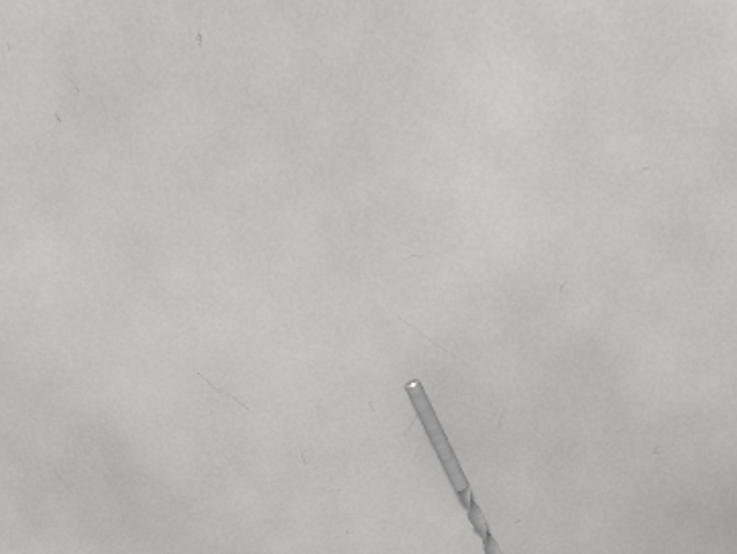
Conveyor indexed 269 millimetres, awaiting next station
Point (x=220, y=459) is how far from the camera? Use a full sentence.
Relative to the camera, point (x=220, y=459) sits at a depth of 216 millimetres.
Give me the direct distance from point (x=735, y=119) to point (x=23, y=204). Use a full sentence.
Between point (x=735, y=119) and point (x=23, y=204), the distance is 140 millimetres.
